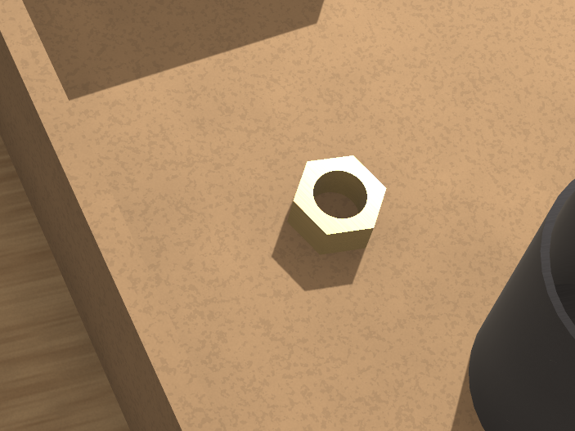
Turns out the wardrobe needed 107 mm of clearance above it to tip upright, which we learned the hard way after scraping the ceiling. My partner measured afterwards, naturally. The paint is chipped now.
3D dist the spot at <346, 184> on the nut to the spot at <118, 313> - 130 mm
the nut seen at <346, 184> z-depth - 615 mm
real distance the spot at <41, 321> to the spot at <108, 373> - 33 mm
